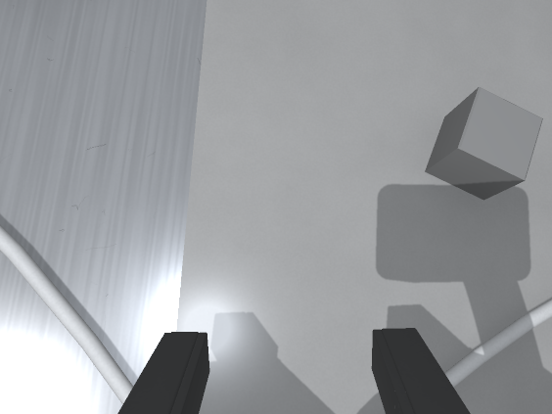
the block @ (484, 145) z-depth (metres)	0.158
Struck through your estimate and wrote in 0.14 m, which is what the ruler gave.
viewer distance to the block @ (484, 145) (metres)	0.14
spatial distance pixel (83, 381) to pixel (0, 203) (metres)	0.055
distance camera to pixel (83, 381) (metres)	0.128
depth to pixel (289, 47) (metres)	0.163
